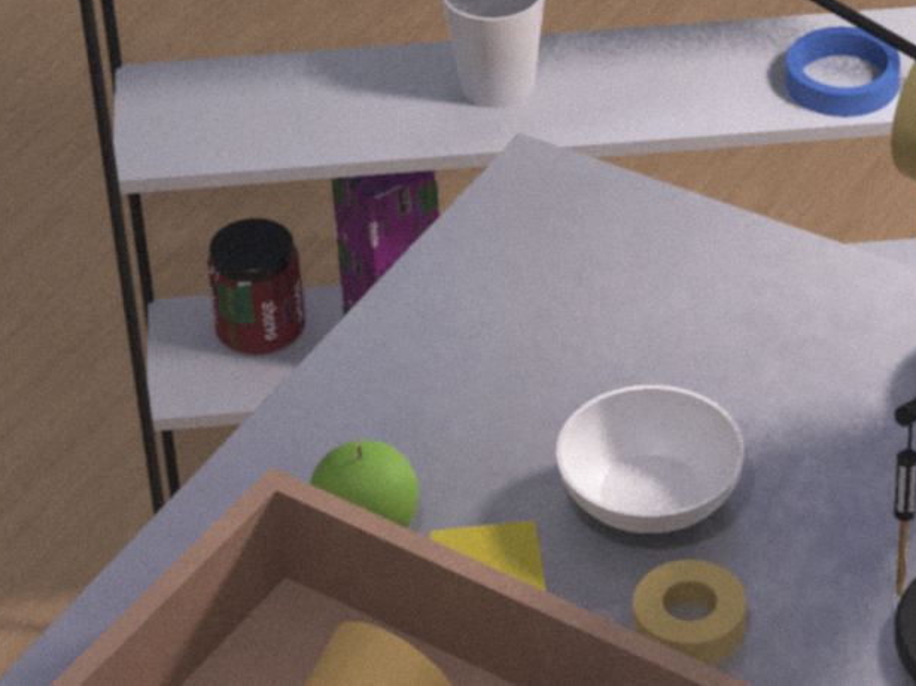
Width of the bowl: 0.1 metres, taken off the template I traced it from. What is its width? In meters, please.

0.1 metres.

